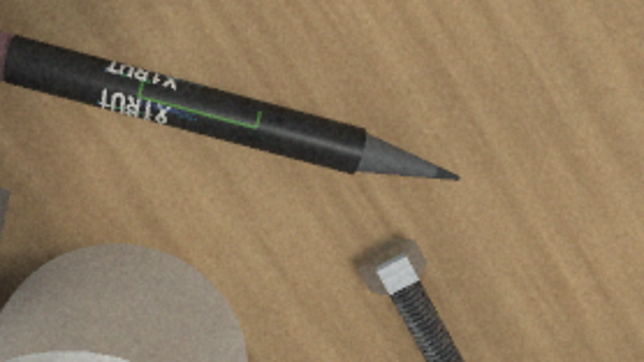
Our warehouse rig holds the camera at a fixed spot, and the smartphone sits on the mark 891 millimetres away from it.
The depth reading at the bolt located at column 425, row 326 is 244 millimetres.
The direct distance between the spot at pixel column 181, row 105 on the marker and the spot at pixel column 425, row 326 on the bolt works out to 92 millimetres.
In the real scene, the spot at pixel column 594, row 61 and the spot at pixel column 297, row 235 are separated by 94 millimetres, point to point.
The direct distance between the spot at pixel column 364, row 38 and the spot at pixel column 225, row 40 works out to 38 millimetres.
